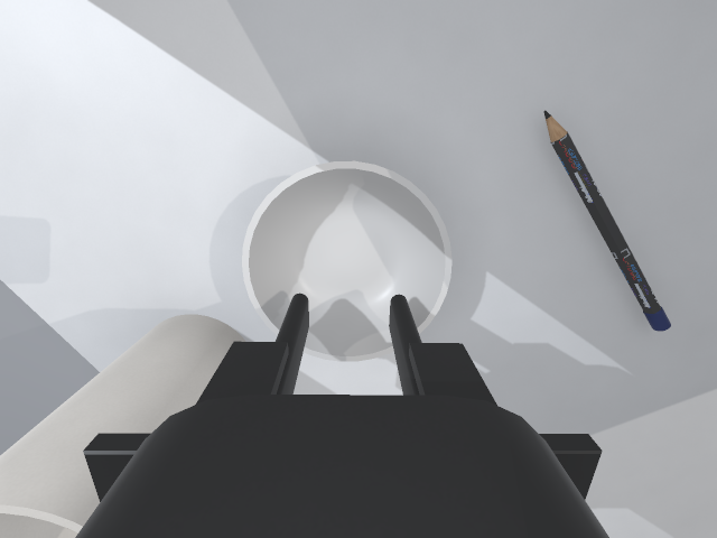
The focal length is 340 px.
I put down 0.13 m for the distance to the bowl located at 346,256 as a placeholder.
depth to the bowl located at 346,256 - 0.18 m
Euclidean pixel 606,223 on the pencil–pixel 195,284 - 0.22 m
